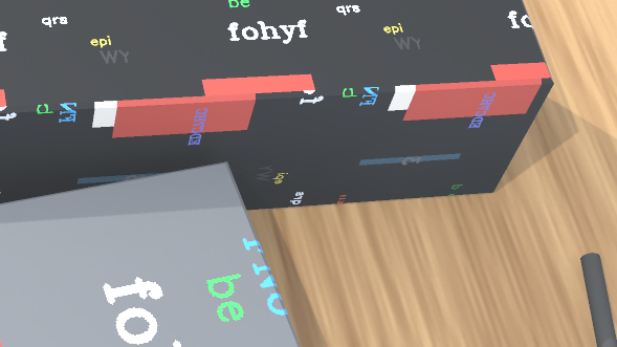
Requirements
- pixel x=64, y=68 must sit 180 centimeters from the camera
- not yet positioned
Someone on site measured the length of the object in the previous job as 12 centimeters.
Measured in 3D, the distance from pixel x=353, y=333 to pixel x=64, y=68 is 7.6 centimeters.
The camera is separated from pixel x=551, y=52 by 33.6 centimeters.
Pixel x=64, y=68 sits 25.7 centimeters from the camera.
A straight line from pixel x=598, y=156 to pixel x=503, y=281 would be 4.2 centimeters long.
